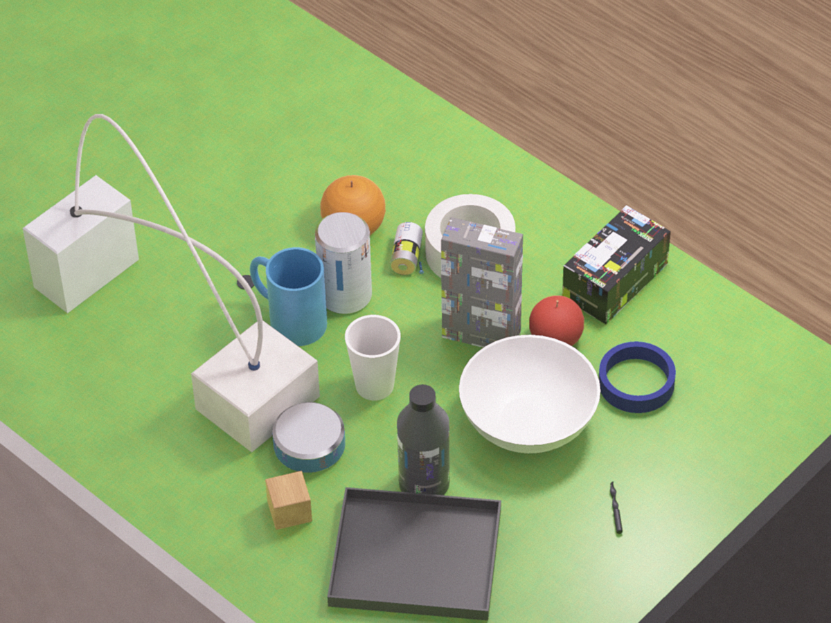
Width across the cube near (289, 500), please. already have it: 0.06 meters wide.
0.06 meters
